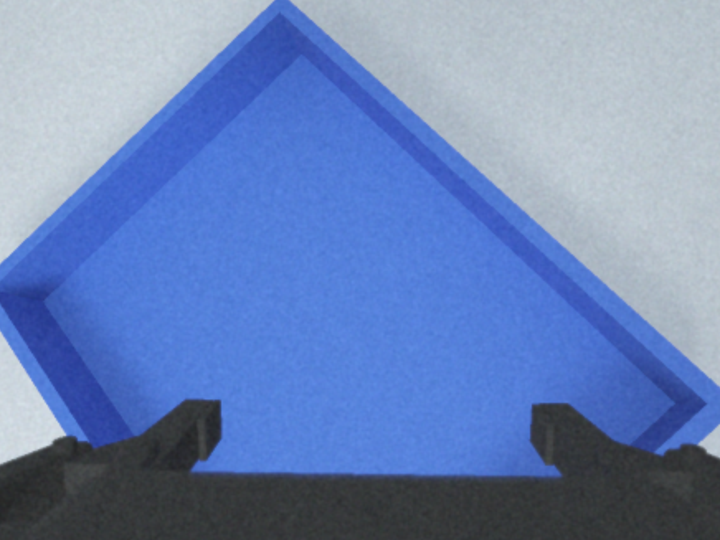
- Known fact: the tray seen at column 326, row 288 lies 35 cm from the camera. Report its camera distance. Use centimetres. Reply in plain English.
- 35 cm.
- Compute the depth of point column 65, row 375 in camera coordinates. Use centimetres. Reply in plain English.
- The depth is 34.6 cm.
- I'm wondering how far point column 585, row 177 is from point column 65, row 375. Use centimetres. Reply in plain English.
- I get 35.5 cm.
